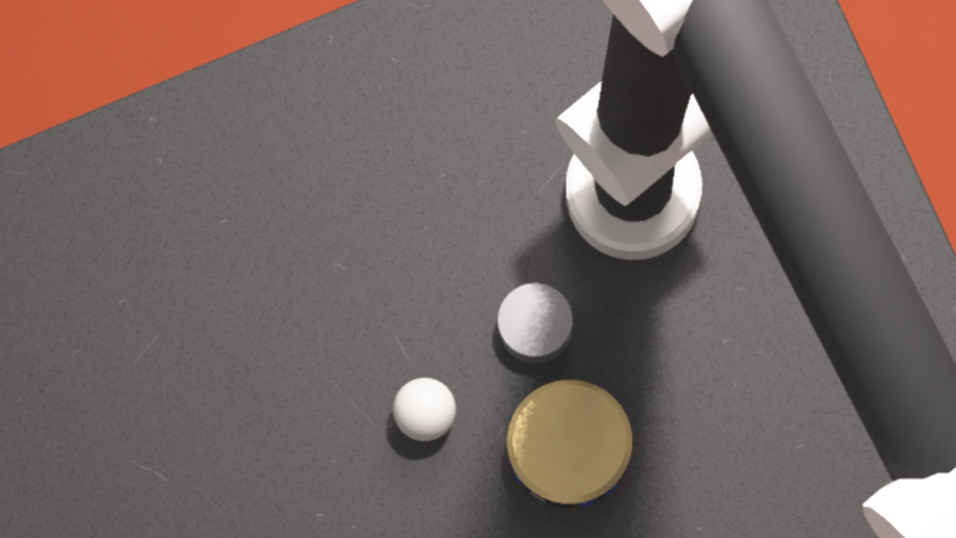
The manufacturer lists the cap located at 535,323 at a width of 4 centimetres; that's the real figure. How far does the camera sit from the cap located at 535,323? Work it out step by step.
True span ≈ 4.0 cm (given)
Opposite edges: (498, 323), (571, 323)
Span in the image = 571 - 498 = 73 px
Focal length ≈ 2720 px
Distance from the camera = focal length · true span / span in the image = 2720 · 4.0 / 73 = 149.0 cm
